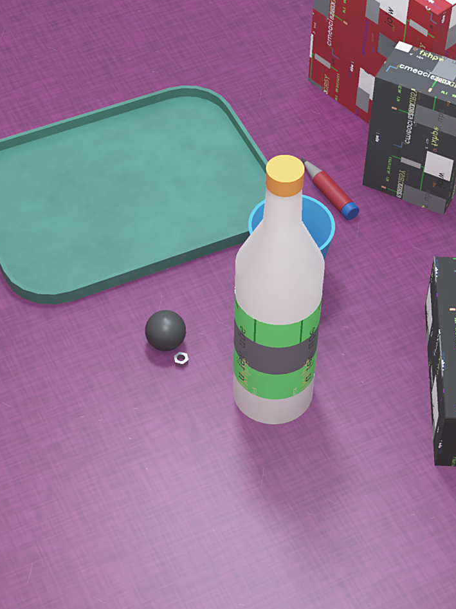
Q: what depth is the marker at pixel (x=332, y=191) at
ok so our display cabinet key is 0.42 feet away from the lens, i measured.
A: approximately 4.9 feet
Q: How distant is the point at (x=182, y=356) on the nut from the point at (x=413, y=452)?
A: approximately 0.8 feet
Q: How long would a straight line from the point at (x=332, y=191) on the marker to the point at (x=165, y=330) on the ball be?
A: approximately 0.9 feet
